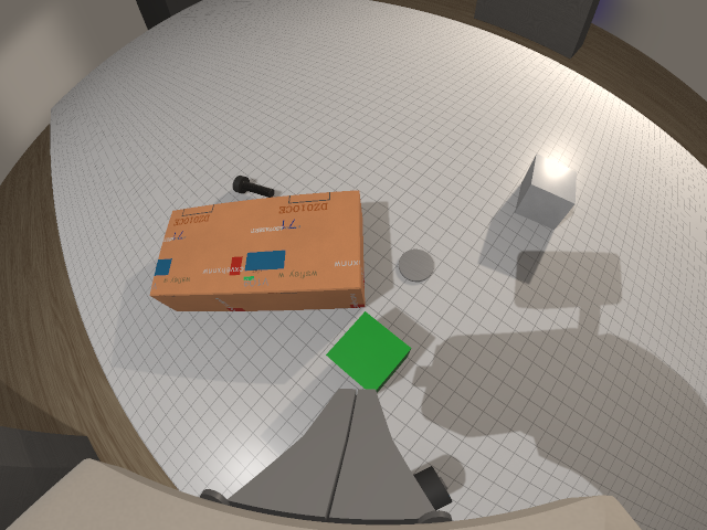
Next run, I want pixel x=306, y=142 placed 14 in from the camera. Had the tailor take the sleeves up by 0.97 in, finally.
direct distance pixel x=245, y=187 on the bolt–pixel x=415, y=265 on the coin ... 6 in.
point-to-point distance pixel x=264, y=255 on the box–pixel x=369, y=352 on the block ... 3 in.
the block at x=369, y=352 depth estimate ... 6 in.
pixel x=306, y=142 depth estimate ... 11 in.
